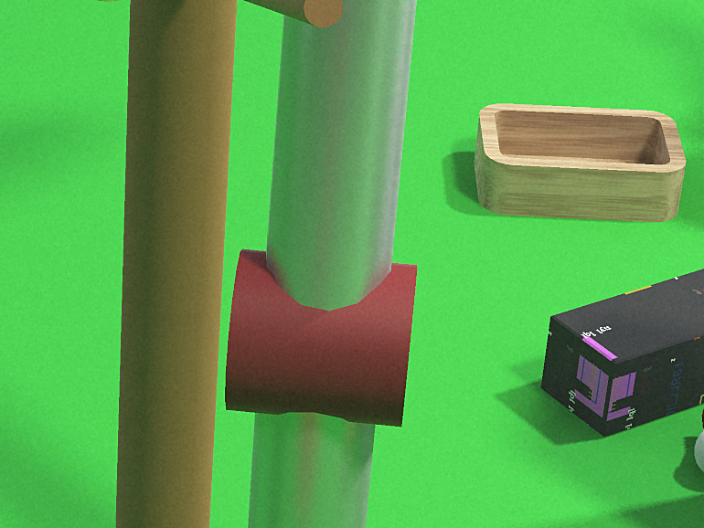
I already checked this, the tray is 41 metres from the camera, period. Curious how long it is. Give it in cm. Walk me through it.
41 metres can't be right, so I'll go by the picture.
Depth ≈ 125.4 cm
Edges: (475, 157), (684, 167)
Size in pixels = √((684 − 475)² + (167 − 157)²) = 209 px
Focal length ≈ 2600 px
Physical size = depth × size in pixels ÷ focal length = 125.4 × 209 ÷ 2600 = 10.1 cm
